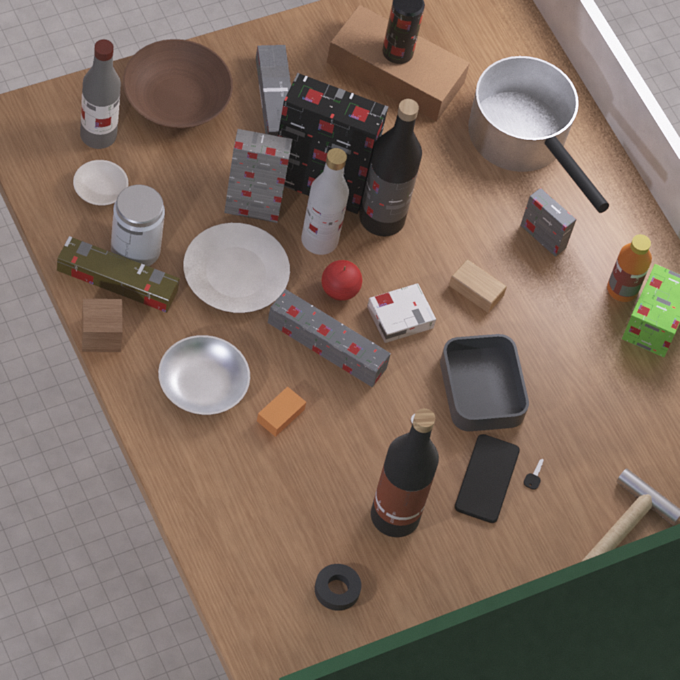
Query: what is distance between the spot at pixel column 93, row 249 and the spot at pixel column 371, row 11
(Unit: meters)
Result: 0.67 meters
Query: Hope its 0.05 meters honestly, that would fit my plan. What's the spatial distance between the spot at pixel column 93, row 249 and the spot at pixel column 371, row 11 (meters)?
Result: 0.67 meters
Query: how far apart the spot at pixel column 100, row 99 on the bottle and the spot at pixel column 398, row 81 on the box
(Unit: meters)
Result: 0.52 meters
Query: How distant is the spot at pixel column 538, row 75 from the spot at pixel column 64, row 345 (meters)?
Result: 1.24 meters
